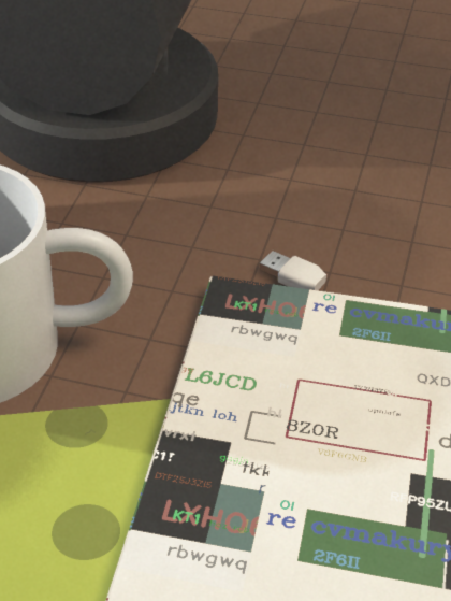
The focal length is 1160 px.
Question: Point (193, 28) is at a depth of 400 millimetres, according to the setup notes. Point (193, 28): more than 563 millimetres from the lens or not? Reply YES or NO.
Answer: NO.

